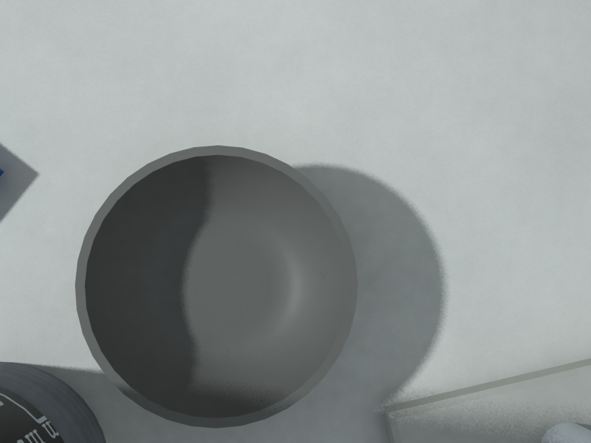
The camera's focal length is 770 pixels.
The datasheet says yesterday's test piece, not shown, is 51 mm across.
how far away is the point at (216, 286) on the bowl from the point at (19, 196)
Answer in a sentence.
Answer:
The 3D distance between the point at (216, 286) on the bowl and the point at (19, 196) comes to 75 mm.
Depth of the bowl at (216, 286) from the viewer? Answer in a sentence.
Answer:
The distance from the camera to the bowl at (216, 286) is 263 mm.
